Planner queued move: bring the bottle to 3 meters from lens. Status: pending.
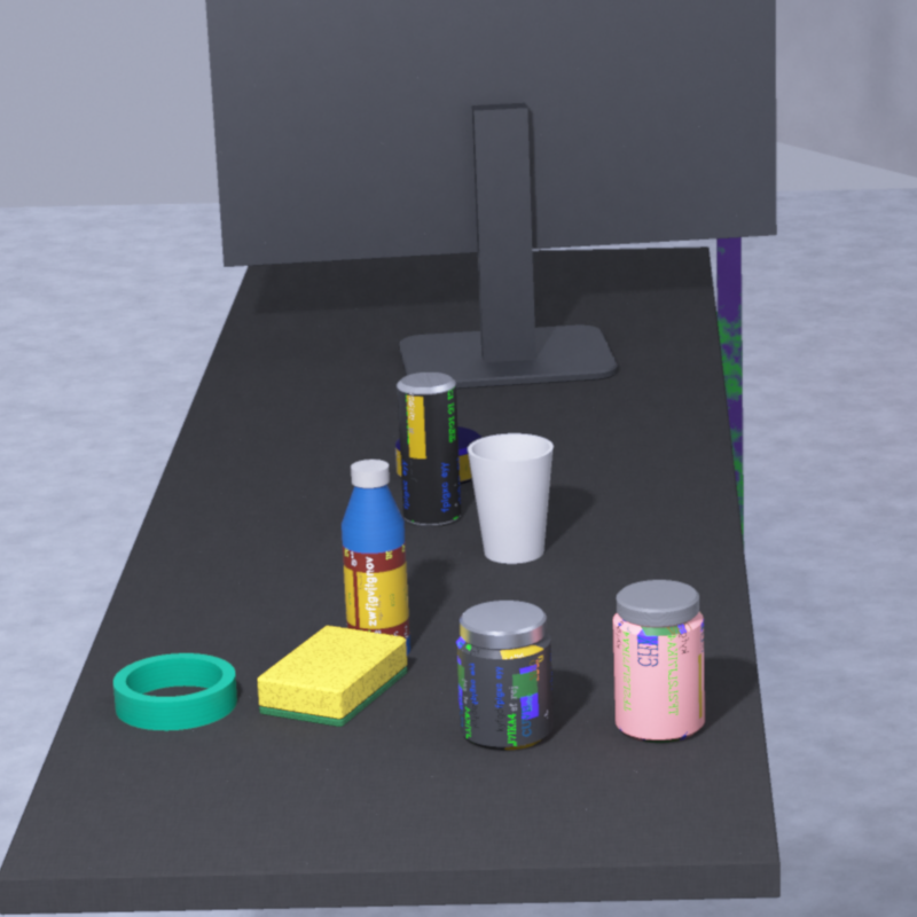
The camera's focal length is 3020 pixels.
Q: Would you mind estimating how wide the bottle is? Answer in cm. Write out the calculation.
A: Depth ≈ 243.3 cm
Opposite edges: (344, 559), (405, 556)
Size in the image = √((405 − 344)² + (559 − 556)²) = 61 px
True size = depth × size in the image / focal length = 243.3 × 61 / 3020 = 4.9 cm
